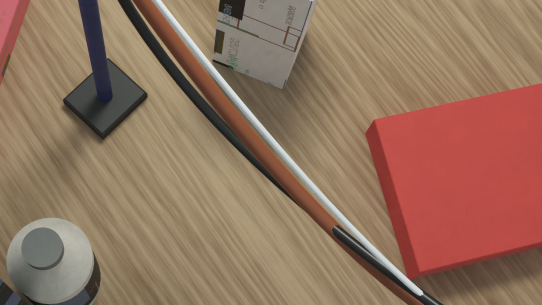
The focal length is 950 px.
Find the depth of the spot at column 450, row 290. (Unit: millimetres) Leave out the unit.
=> 889
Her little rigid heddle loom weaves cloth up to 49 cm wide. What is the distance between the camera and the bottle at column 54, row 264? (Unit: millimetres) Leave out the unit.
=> 703
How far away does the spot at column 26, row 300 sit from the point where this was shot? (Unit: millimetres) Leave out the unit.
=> 846
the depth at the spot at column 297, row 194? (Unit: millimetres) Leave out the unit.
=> 670
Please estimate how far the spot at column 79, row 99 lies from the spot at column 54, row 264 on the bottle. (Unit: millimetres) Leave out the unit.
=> 228
